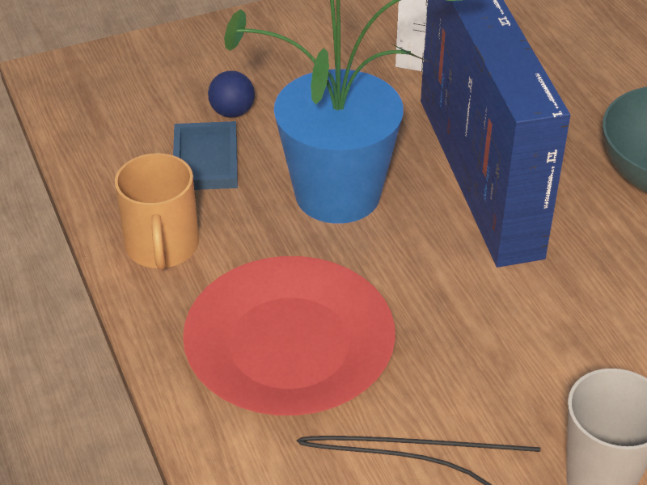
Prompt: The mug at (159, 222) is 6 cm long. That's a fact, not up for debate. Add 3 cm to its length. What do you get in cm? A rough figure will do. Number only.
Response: 9

